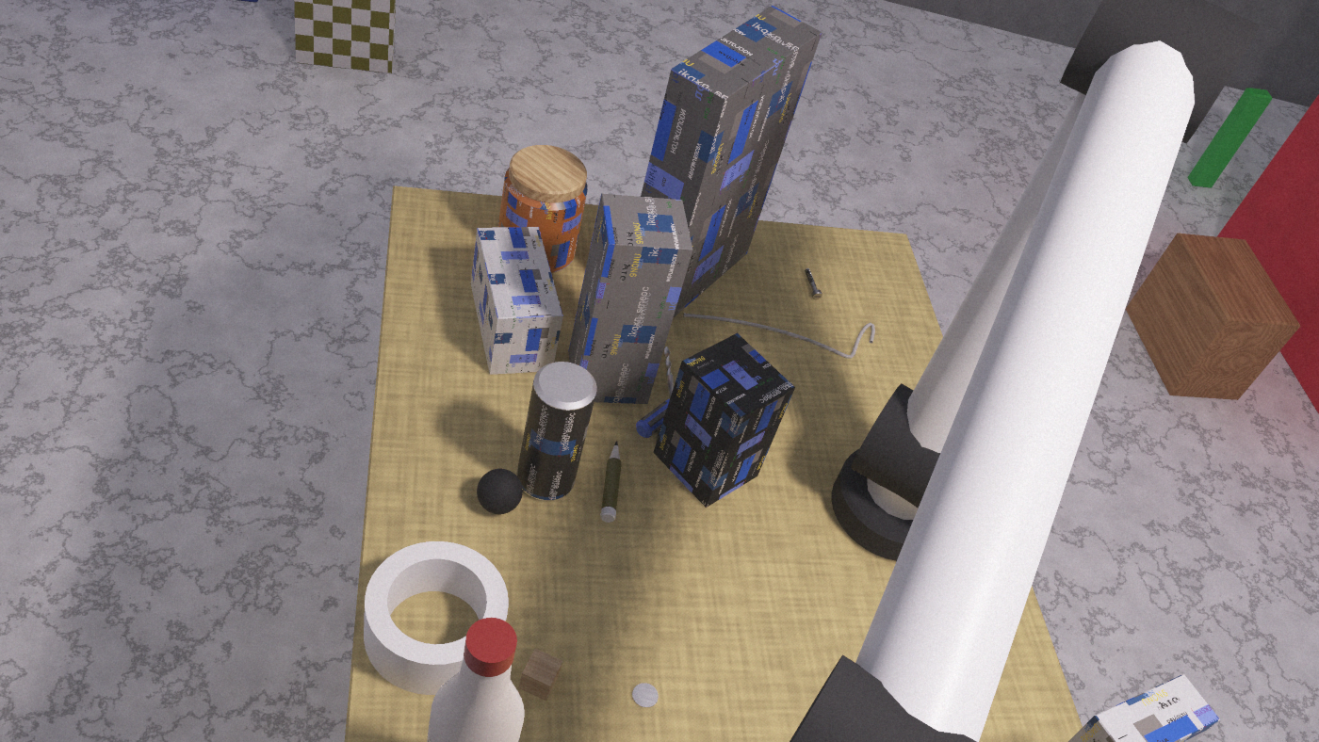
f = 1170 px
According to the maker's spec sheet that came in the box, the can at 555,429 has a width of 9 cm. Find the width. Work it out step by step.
Physical size ≈ 9.0 cm (given)
Answer: 9.0 cm
